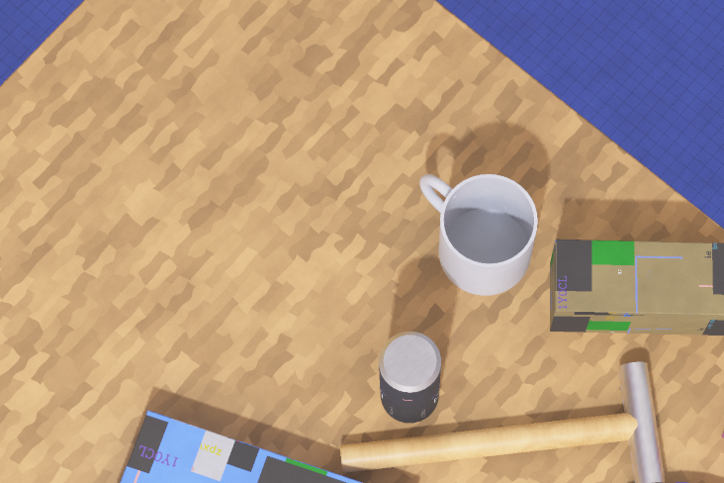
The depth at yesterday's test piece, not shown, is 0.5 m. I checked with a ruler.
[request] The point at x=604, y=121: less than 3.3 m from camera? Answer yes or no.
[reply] Yes
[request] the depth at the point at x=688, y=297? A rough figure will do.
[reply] 1.8 m
